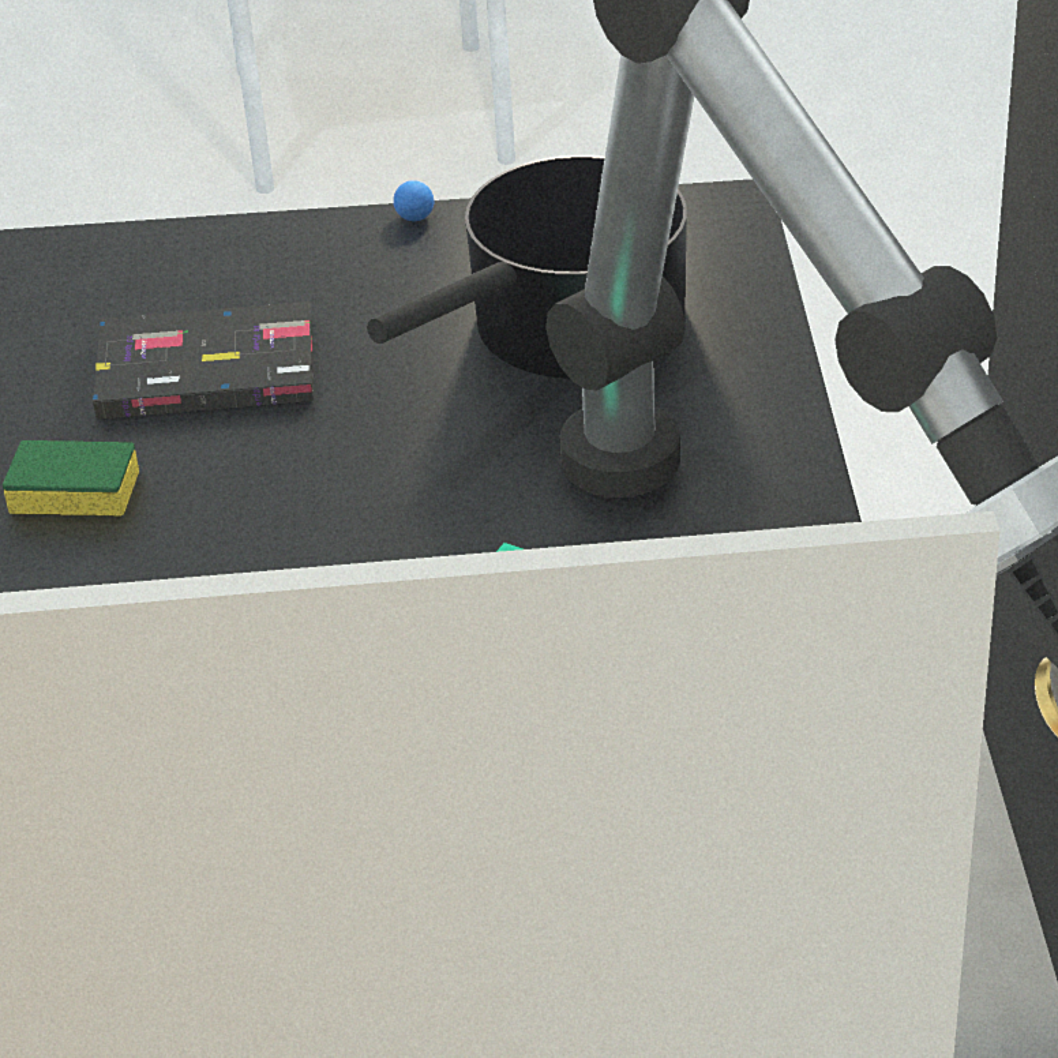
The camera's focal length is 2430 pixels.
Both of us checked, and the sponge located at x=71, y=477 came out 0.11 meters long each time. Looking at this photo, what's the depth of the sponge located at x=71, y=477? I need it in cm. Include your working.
Physical size = 11.0 cm (given)
Edges: (6, 476), (135, 479)
Apparent size = sqrt((135 - 6)**2 + (479 - 476)**2) = 129 px
Distance from the camera = focal length * physical size / apparent size = 2430 * 11.0 / 129 = 207.2 cm
